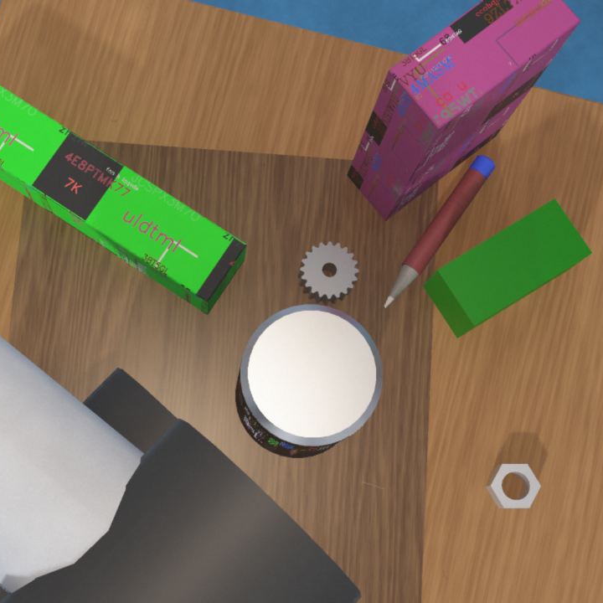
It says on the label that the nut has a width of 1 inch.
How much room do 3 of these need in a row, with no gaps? 3 inches
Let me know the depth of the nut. 22 inches
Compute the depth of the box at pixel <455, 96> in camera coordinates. 17.9 inches
